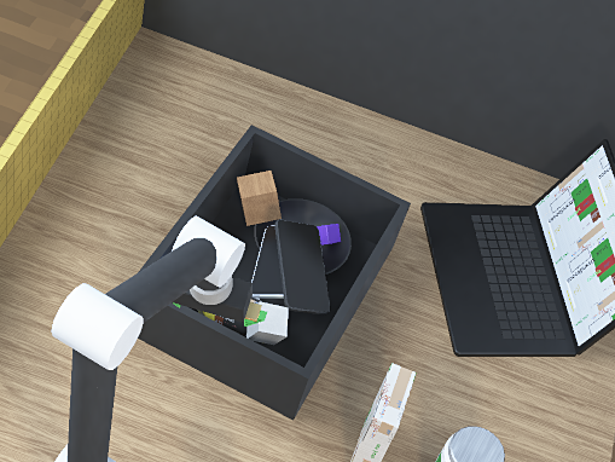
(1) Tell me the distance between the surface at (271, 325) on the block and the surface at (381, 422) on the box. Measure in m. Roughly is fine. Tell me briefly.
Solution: Around 0.2 m.
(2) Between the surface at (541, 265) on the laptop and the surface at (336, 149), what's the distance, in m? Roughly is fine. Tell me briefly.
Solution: It comes to 0.4 m.
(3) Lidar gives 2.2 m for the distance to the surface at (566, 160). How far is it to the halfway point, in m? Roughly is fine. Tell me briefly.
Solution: That would be 1.1 m.
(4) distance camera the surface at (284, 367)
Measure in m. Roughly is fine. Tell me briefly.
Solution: 1.7 m.
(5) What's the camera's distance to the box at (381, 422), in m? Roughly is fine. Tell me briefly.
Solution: 1.6 m.
